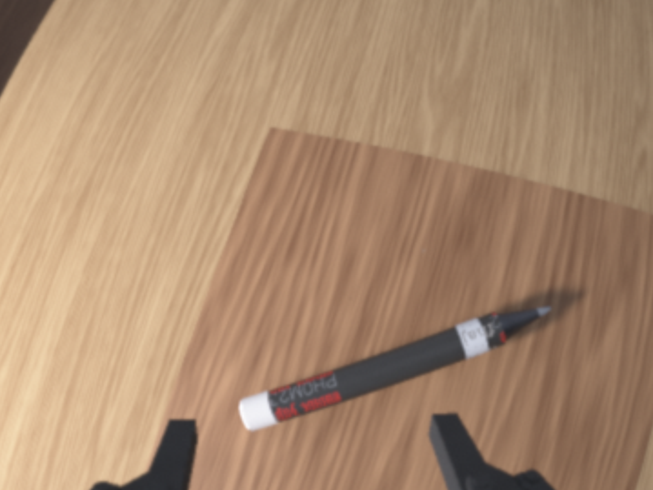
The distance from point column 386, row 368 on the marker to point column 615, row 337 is 0.11 metres.
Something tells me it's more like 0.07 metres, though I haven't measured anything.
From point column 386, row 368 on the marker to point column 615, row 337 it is 0.11 metres.
